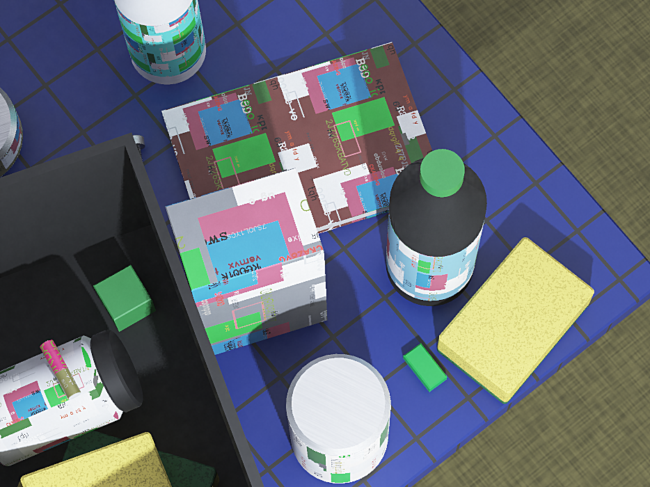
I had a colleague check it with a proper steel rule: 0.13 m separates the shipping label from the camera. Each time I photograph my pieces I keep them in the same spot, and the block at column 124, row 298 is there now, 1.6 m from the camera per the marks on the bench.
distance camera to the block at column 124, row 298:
1.6 m.
